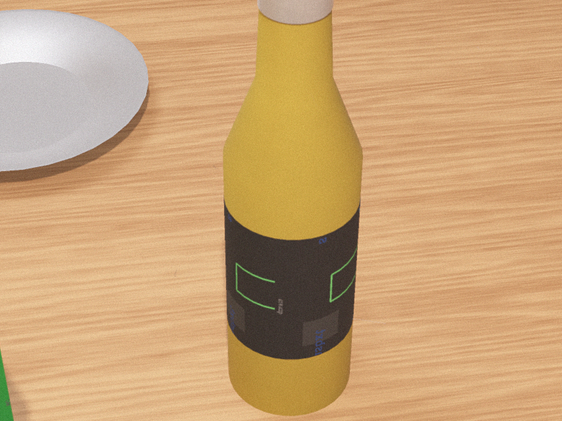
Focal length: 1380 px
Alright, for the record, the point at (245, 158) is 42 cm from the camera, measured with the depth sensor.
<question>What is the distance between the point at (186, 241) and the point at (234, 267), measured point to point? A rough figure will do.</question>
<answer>roughly 10 cm</answer>
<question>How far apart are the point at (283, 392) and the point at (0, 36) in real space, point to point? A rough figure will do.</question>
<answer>roughly 26 cm</answer>
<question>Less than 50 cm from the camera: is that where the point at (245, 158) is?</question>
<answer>yep</answer>
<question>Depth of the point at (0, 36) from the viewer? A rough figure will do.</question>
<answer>roughly 64 cm</answer>
